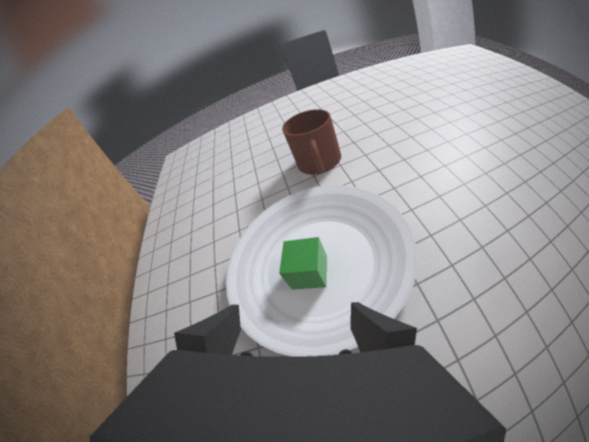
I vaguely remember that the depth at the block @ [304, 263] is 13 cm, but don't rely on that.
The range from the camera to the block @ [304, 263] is 26 cm.
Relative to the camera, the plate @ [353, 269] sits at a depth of 29 cm.
